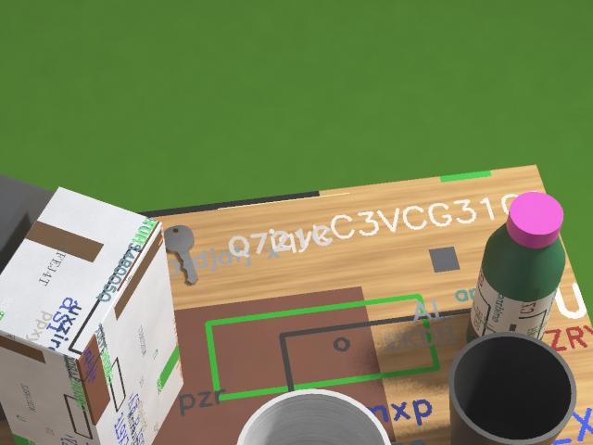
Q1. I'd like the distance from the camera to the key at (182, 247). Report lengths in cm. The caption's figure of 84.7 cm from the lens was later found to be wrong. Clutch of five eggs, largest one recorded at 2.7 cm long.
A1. 85 cm

